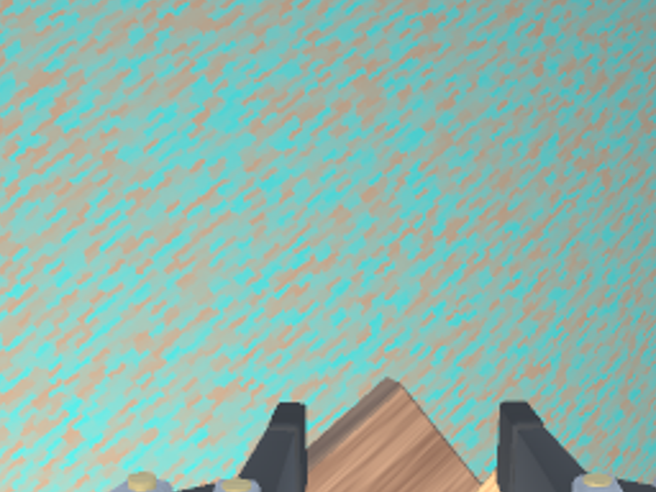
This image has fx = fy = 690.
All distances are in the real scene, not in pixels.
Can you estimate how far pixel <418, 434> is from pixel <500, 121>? 104.7 cm
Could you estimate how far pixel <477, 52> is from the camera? 135.1 cm
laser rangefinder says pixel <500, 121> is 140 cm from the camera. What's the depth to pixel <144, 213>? 116.9 cm
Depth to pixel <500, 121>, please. 140 cm
